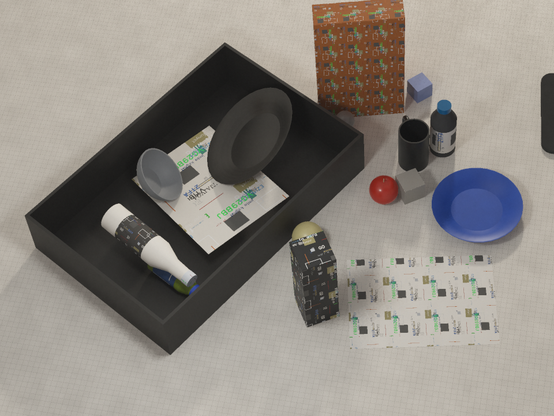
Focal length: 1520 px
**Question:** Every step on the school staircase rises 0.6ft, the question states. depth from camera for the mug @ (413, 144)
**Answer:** About 10.4ft.

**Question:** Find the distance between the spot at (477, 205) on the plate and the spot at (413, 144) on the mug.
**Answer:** About 0.6ft.

